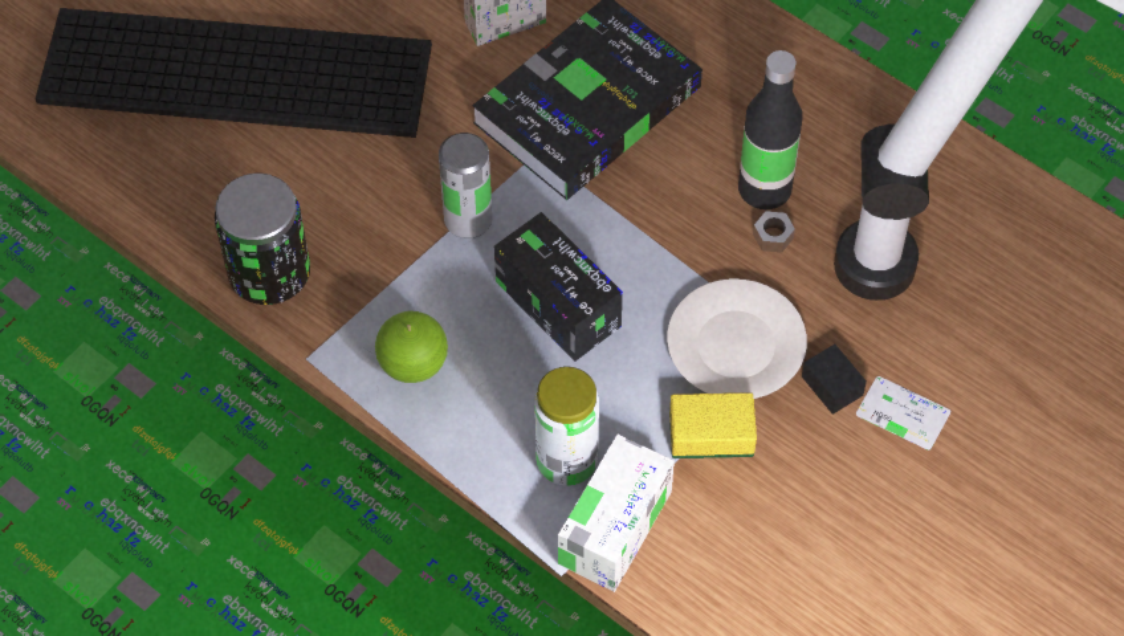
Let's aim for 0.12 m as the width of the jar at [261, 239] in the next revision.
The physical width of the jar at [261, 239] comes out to 0.09 m.
